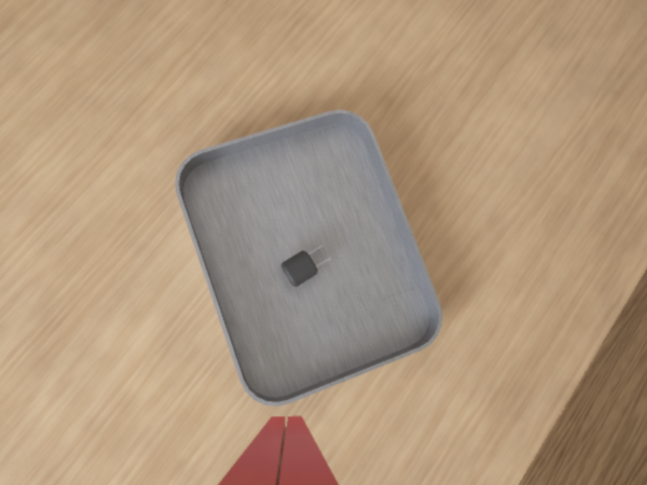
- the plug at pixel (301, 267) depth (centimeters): 41.5
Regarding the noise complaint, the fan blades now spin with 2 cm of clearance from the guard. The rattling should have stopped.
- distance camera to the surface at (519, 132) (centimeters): 48.7
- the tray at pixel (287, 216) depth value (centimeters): 44.2
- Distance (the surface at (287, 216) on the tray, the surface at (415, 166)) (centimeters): 13.2
